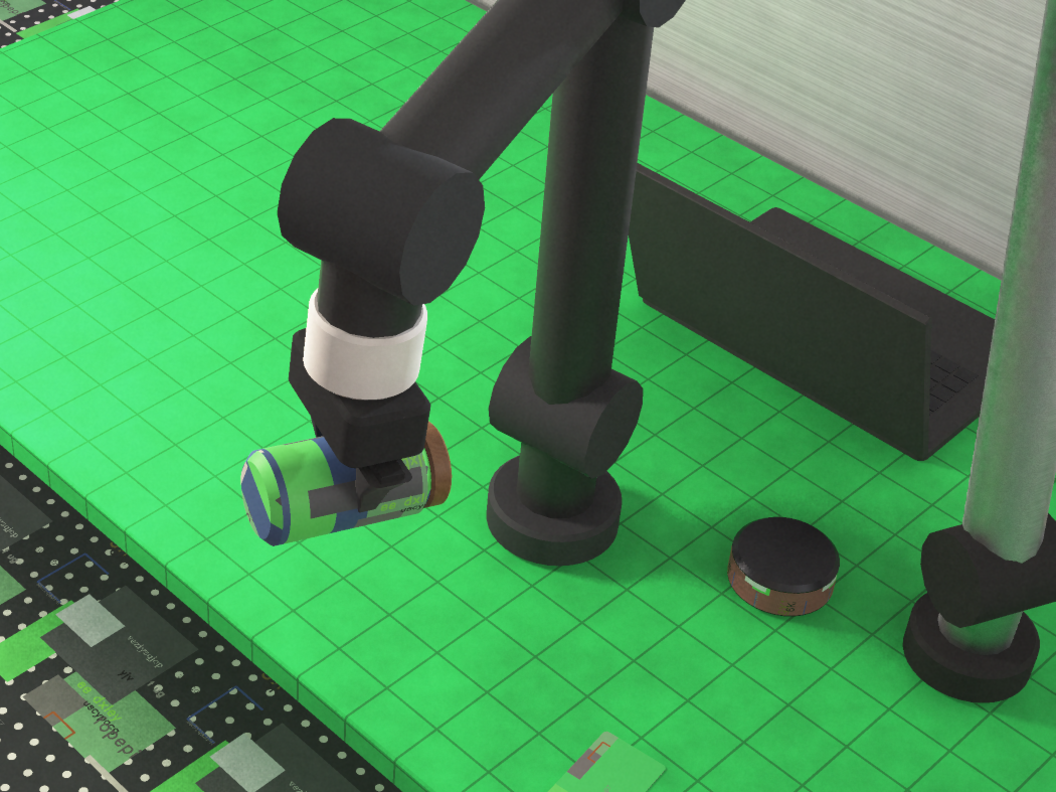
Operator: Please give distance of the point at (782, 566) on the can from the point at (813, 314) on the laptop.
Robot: 0.23 m
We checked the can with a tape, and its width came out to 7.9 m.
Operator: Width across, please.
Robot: About 0.08 m, going by the photo. Is 7.9 m a typo?
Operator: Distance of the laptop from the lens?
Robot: 1.62 m
